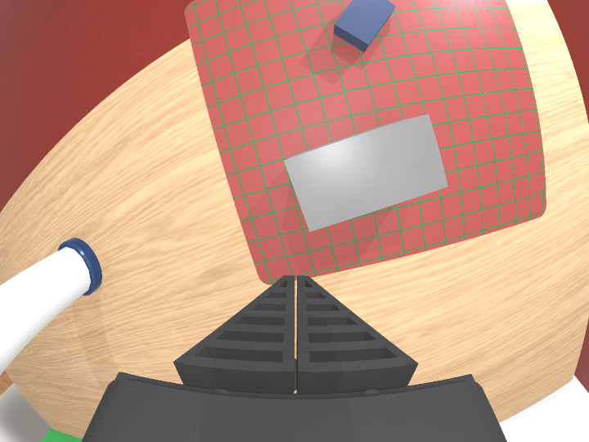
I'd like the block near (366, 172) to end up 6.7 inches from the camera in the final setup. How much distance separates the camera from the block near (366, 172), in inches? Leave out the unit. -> 7.7
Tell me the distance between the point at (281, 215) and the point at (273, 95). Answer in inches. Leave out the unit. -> 4.9
